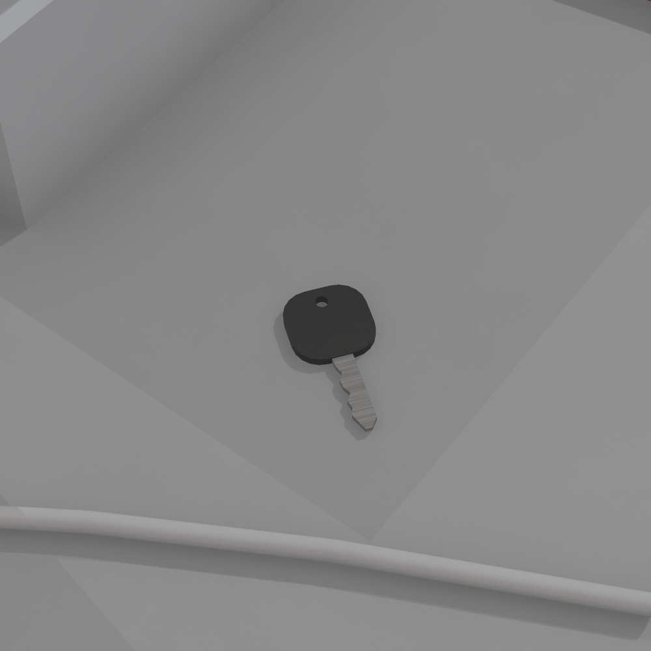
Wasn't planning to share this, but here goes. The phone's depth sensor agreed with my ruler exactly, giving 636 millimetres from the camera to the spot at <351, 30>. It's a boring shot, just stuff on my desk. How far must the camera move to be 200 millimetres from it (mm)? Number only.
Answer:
436
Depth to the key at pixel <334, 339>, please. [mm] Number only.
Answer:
543
